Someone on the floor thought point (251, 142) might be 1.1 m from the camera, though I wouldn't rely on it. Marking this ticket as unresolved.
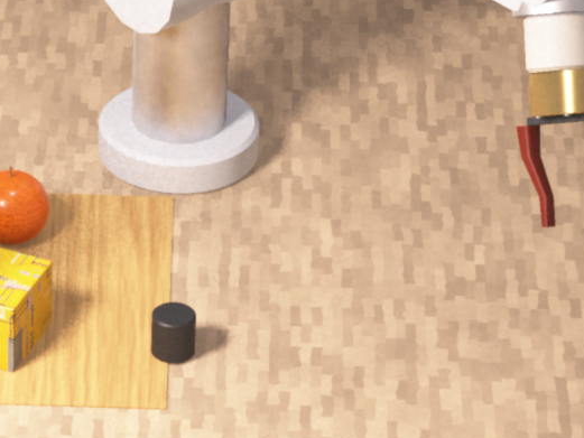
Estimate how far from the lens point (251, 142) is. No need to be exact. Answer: ~3.4 m
